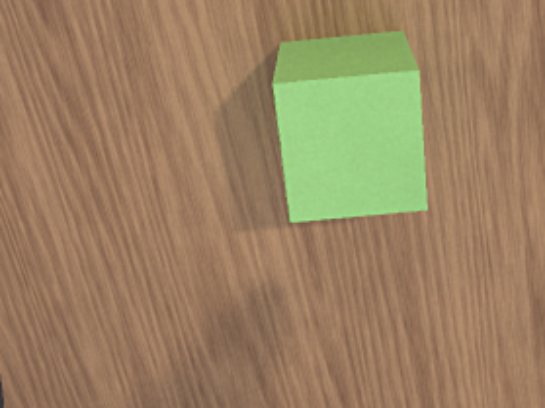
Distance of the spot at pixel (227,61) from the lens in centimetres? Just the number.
23
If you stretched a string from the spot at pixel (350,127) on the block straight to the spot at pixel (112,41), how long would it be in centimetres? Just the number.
7.7
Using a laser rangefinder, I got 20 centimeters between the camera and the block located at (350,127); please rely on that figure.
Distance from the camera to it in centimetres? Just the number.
20
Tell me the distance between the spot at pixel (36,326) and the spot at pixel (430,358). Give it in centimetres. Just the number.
13
